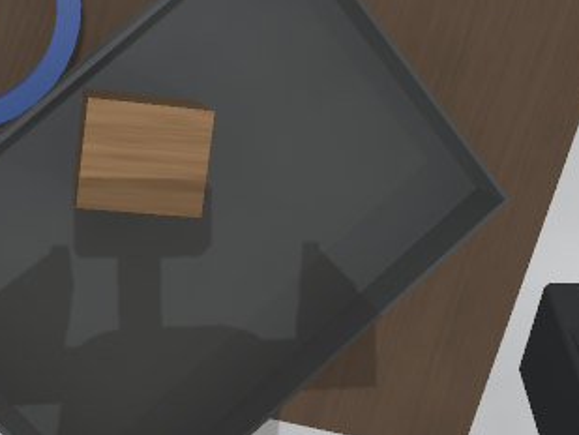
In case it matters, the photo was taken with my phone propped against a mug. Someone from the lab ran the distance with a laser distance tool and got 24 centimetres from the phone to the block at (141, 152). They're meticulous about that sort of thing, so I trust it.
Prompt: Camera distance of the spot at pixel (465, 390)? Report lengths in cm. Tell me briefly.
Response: 32.6 centimetres.

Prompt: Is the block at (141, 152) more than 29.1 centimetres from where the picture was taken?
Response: no

